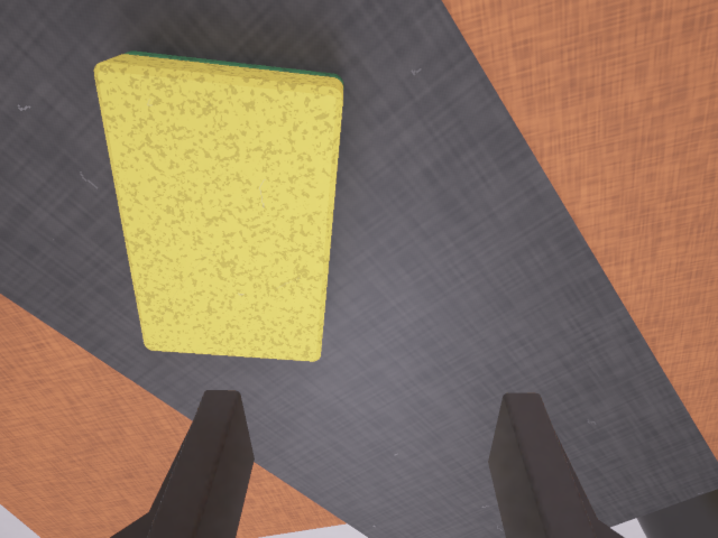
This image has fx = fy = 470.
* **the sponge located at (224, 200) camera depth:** 6.2 inches.
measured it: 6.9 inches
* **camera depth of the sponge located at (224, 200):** 6.9 inches.
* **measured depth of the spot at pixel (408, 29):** 6.7 inches.
